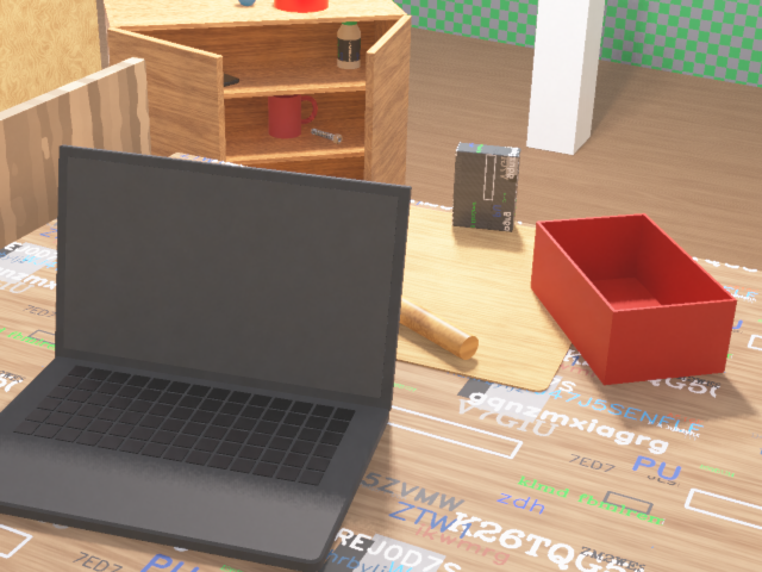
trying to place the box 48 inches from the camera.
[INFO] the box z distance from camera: 54.2 inches
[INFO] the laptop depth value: 41.8 inches
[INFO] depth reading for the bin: 50.6 inches
